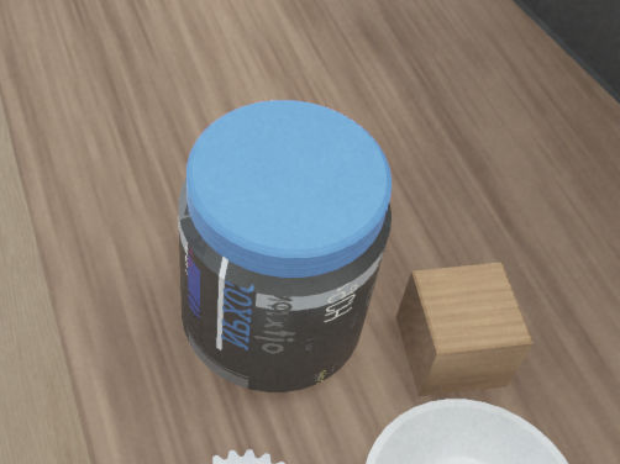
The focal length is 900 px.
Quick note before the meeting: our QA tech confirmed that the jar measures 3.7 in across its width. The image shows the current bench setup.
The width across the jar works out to 3.7 in.
